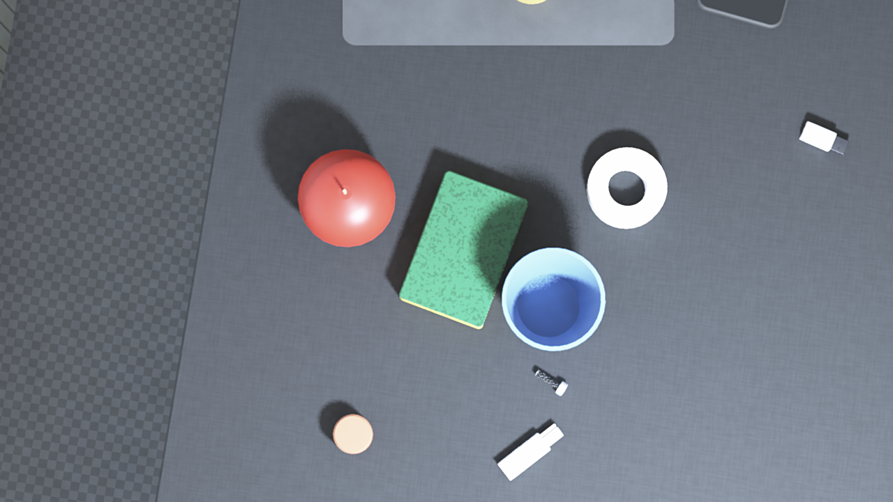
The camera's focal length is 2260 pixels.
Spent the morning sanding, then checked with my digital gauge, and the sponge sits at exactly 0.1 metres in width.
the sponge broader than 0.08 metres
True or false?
True.

